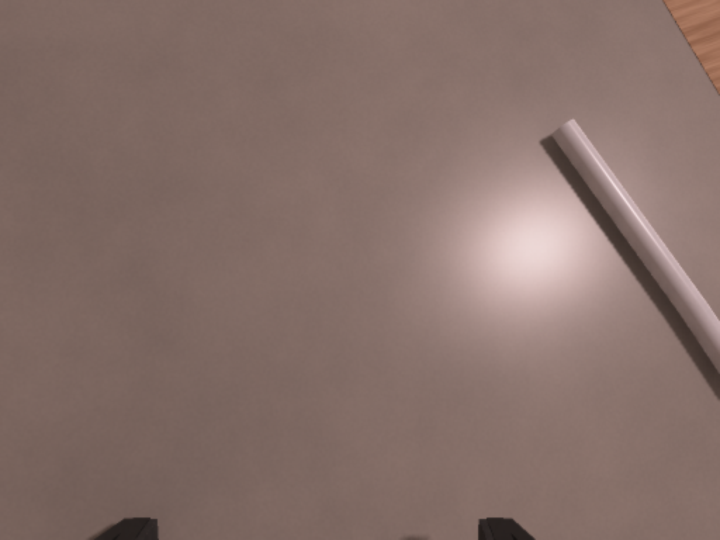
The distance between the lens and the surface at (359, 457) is 0.117 m.
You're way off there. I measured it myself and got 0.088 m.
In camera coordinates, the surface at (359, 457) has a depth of 0.088 m.
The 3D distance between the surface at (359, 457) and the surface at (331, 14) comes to 0.088 m.
